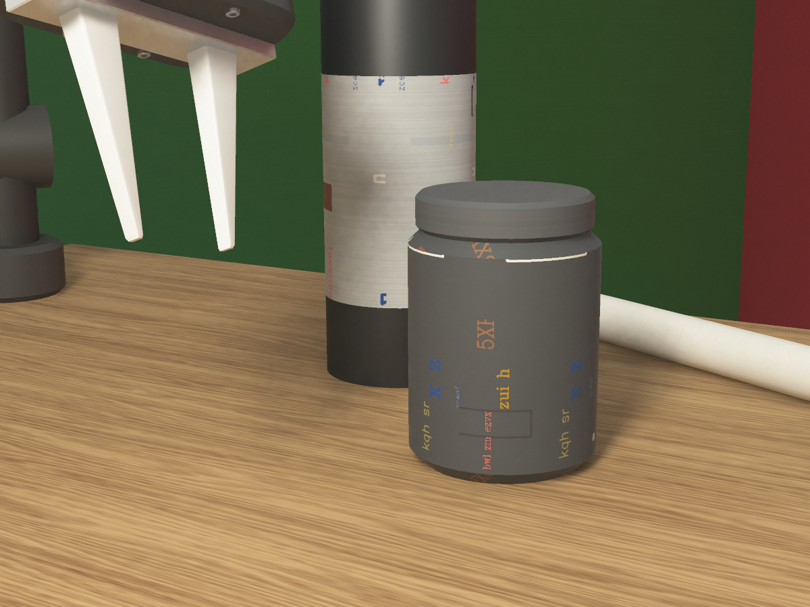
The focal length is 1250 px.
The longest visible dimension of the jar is 5 inches.
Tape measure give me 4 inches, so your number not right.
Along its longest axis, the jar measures 4 inches.
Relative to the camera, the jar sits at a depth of 15 inches.
